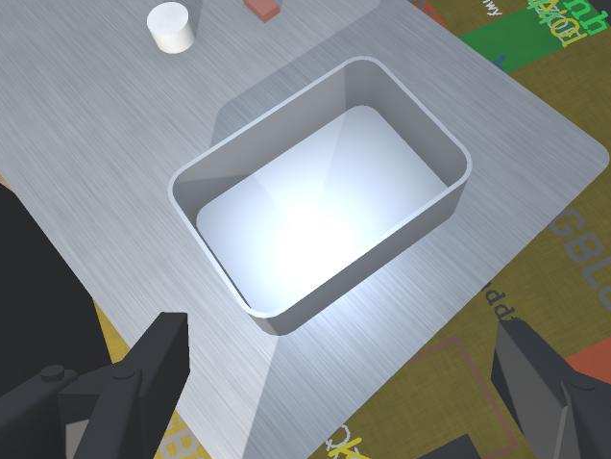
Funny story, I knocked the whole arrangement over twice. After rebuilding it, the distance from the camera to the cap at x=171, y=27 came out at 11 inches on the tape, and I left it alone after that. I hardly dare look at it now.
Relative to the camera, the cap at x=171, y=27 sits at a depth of 11 inches.
